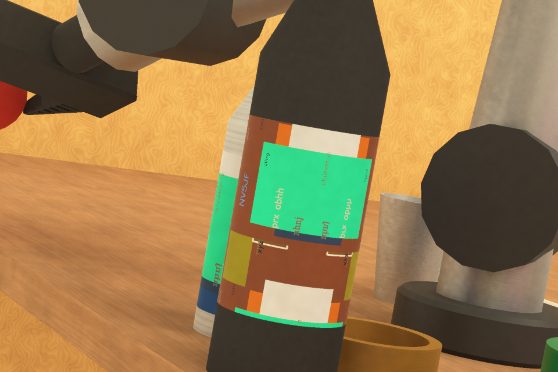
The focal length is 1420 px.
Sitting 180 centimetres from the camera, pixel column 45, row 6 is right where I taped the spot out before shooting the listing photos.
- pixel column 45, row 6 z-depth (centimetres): 180
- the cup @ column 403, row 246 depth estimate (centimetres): 109.2
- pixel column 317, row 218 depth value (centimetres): 71.9
